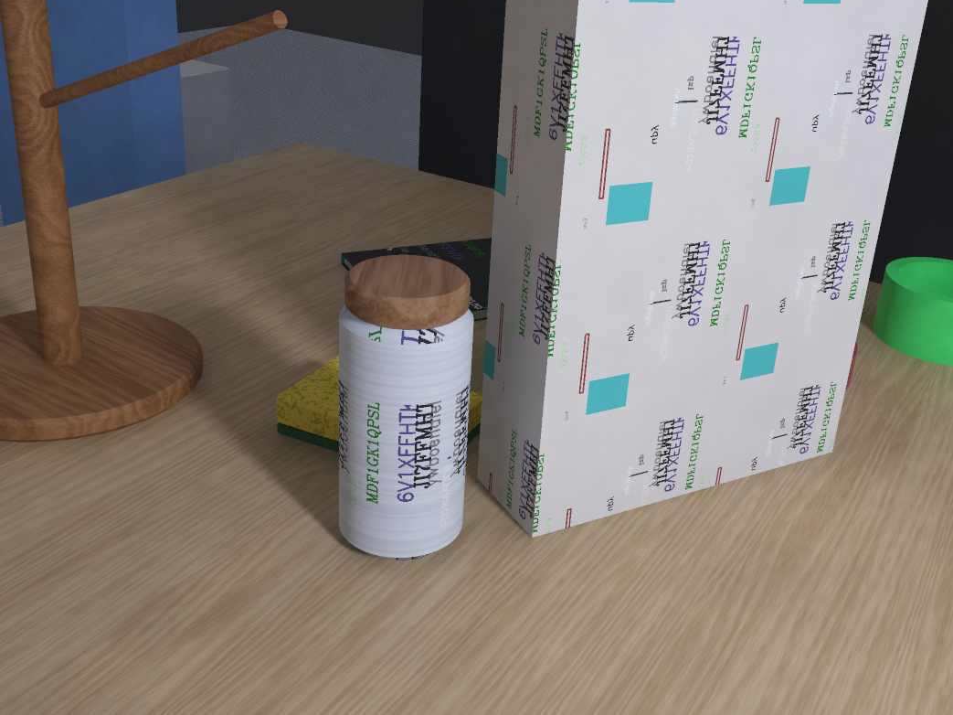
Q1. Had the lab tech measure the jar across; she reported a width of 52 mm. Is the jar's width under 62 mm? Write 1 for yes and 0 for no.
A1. 1

